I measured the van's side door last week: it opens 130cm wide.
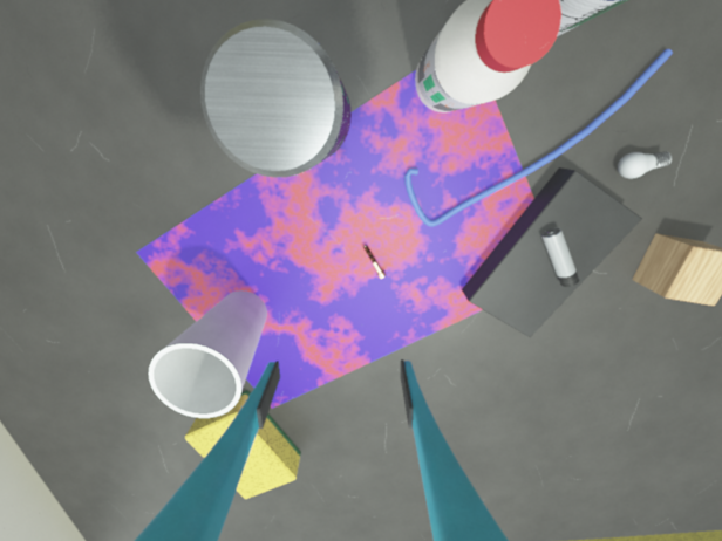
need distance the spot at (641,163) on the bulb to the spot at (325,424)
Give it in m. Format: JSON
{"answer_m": 0.397}
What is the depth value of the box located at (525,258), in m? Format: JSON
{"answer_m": 0.289}
